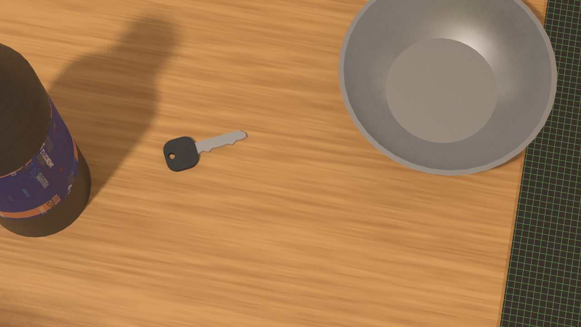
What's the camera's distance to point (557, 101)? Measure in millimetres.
1590
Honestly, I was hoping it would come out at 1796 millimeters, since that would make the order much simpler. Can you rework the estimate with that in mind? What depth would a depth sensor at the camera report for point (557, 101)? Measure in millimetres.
1590
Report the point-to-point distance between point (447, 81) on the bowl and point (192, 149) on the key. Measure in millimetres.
151
